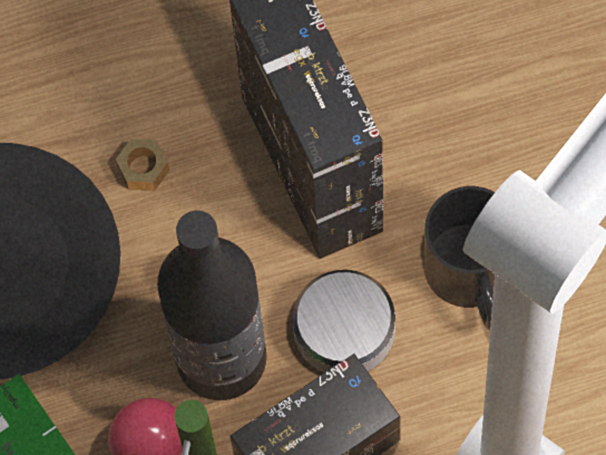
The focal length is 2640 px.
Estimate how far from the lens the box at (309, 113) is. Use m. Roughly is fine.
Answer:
2.1 m
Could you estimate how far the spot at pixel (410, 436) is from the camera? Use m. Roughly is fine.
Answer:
2.2 m
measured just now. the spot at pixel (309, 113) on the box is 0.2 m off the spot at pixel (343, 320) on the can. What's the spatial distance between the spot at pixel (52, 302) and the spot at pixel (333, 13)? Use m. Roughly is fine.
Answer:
0.3 m
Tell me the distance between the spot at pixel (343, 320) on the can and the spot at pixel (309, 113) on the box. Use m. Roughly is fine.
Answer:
0.2 m
